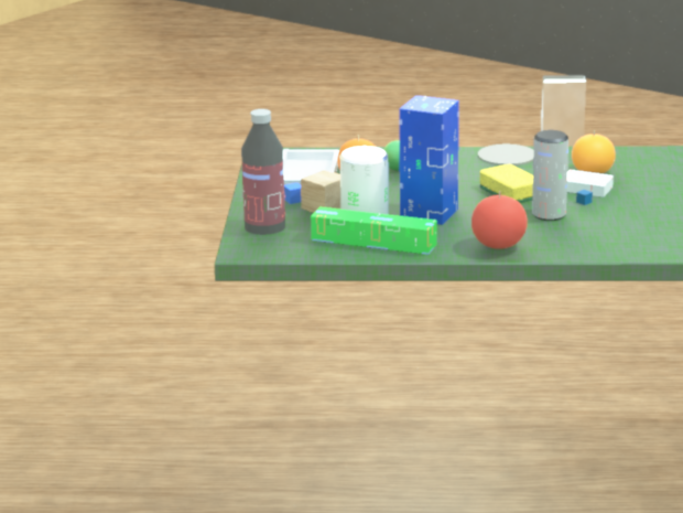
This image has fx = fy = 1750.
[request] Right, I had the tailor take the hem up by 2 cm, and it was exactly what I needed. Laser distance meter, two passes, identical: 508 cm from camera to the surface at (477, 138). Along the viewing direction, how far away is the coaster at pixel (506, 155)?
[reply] Relative to the camera, the coaster at pixel (506, 155) sits at a depth of 300 cm.
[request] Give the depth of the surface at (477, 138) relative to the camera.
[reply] The surface at (477, 138) has a depth from the camera of 508 cm.
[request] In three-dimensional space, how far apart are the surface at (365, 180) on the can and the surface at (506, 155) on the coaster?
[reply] The distance from the surface at (365, 180) on the can to the surface at (506, 155) on the coaster is 40 cm.
